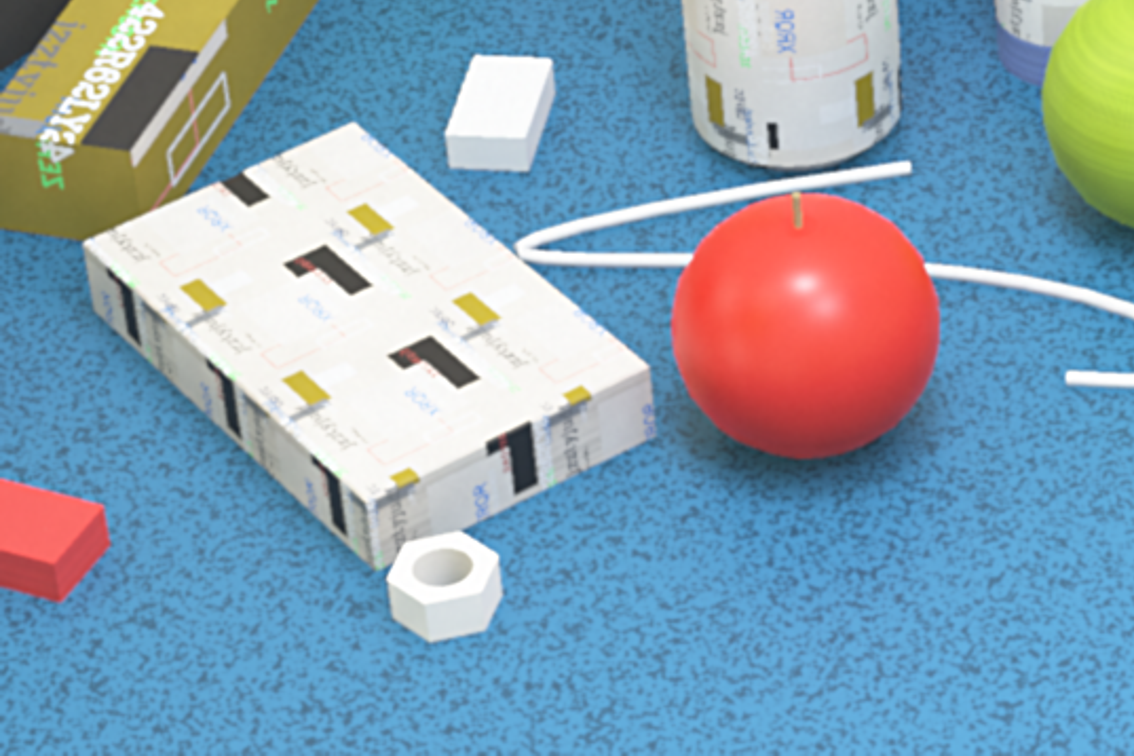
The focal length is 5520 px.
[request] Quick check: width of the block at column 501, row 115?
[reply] 0.03 m.
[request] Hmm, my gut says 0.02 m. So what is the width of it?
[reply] 0.03 m.
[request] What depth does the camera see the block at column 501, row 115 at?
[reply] 1.61 m.
